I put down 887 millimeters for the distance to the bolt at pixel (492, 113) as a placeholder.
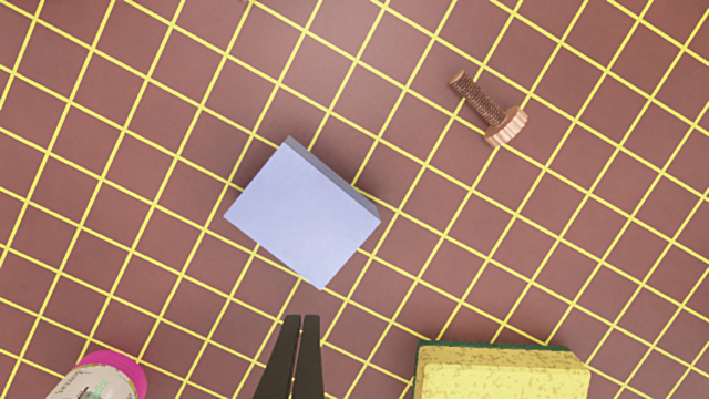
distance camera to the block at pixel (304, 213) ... 255 millimeters.
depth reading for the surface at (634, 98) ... 284 millimeters.
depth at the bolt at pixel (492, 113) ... 267 millimeters.
